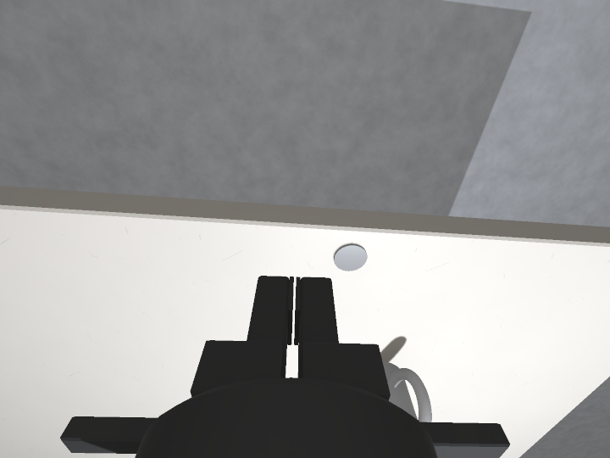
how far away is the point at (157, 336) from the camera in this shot 27.8 centimetres.
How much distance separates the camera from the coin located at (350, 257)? 23.3 centimetres.
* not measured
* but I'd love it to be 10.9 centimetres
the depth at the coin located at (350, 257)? 23.3 centimetres.
